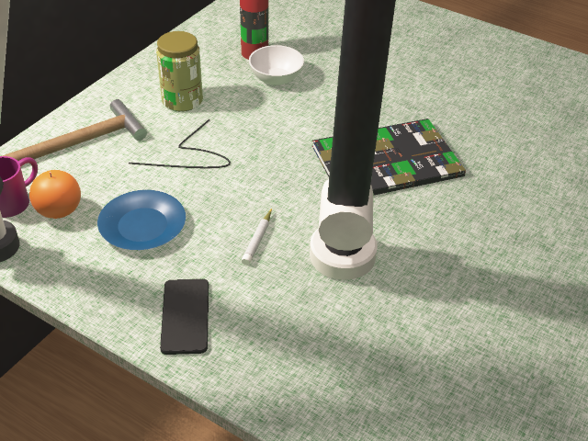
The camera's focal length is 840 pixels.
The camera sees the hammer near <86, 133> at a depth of 5 feet.
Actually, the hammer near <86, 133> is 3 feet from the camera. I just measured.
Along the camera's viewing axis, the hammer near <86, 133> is 3 feet out.
